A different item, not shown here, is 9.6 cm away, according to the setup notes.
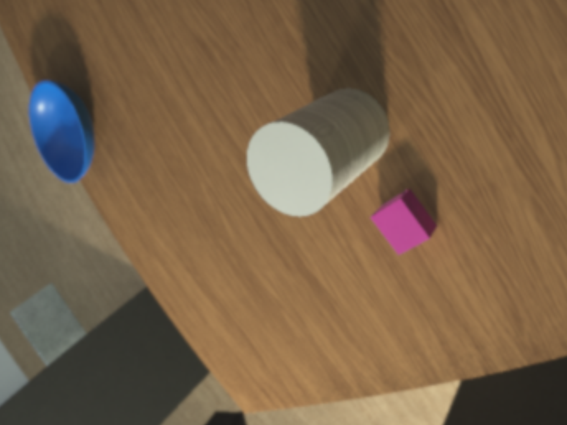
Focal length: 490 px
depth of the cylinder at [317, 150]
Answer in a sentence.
It's 22.8 cm away.
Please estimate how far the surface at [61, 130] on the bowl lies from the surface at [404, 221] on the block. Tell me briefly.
Estimated: 36.3 cm.
